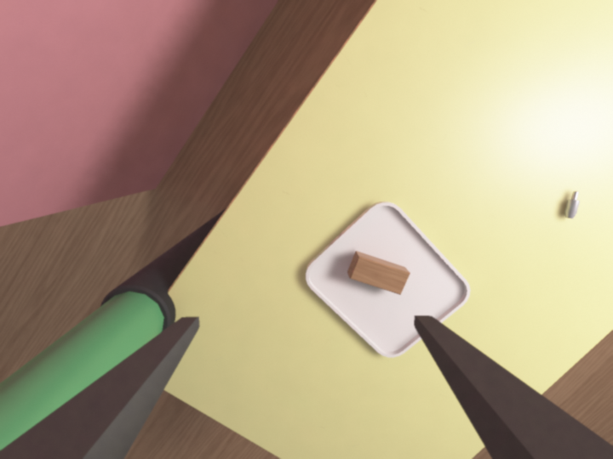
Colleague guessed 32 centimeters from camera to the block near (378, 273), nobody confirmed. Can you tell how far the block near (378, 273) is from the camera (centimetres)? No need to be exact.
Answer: 38
